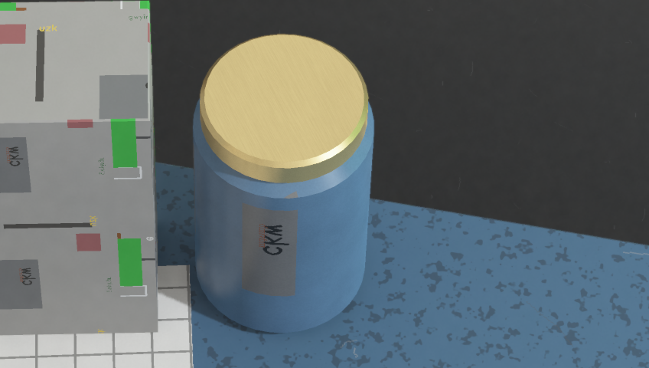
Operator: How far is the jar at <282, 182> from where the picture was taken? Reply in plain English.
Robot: Roughly 1.25 m from the viewpoint.
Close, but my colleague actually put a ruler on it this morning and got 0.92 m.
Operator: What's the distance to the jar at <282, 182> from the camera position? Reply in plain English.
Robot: The depth is 0.92 m.
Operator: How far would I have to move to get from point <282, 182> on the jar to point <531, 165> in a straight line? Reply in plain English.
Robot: Straight line: 0.39 m.
